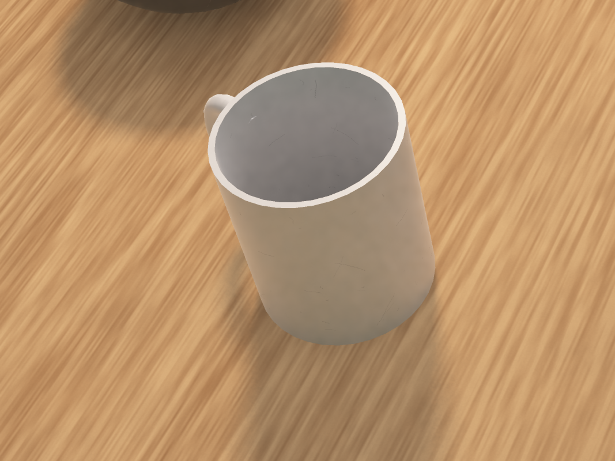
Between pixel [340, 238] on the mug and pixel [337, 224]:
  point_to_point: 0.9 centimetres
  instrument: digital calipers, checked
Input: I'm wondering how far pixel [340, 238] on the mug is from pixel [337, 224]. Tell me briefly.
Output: Based on your figure, 0.9 centimetres.
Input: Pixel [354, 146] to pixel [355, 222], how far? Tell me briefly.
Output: 8.2 centimetres
